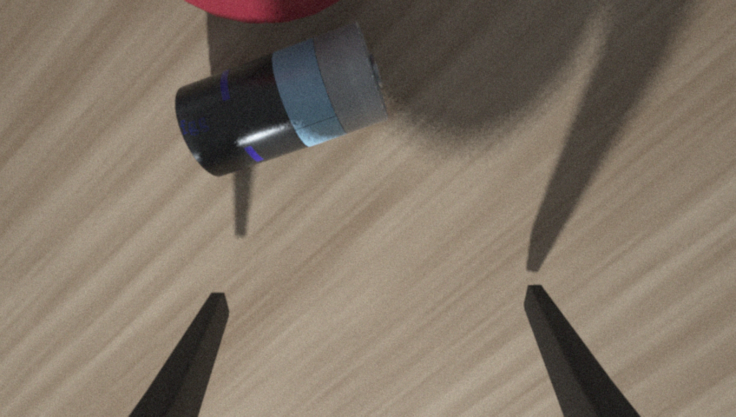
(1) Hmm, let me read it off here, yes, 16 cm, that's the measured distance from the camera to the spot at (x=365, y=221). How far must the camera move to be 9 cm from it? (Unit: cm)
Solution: 7 cm.
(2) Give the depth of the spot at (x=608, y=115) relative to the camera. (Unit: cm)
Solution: 14.7 cm.
